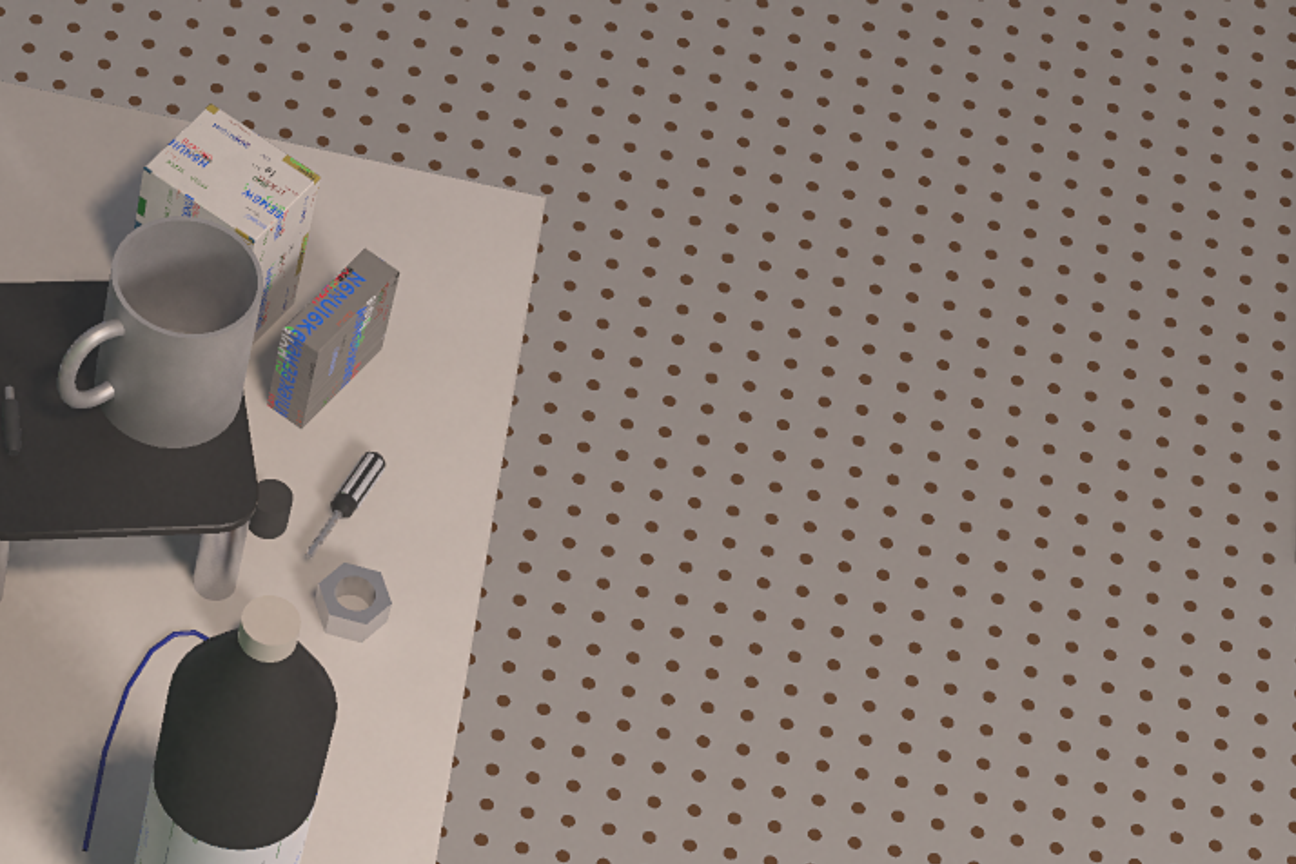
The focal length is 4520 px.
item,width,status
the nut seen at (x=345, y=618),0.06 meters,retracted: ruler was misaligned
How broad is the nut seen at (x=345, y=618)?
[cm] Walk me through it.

Distance ≈ 263.5 cm
Edges: (316, 592), (389, 612)
Size in pixels = sqrt((389 - 316)^2 + (612 - 592)^2) = 76 px
Actual size = distance * size in pixels / focal length = 263.5 * 76 / 4520 = 4.4 cm
